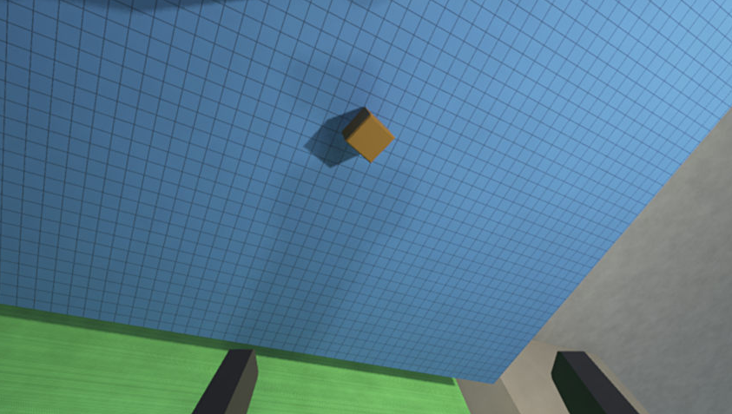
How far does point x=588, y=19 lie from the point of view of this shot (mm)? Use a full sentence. Measured from the camera, point x=588, y=19 is 315 millimeters away.
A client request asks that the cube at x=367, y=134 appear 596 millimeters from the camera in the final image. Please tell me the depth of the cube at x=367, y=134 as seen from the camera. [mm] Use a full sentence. The distance from the camera to the cube at x=367, y=134 is 298 millimeters.
